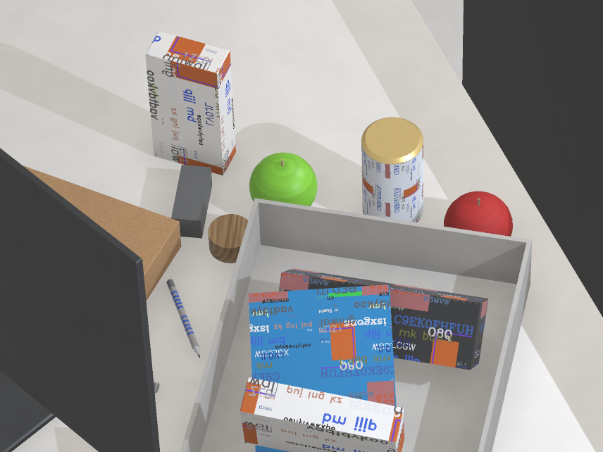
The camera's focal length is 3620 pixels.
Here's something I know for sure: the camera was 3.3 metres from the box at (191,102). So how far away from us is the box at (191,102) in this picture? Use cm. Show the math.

Depth ≈ 330.0 cm (as stated)
There's nothing to calculate: the depth is 330.0 cm.
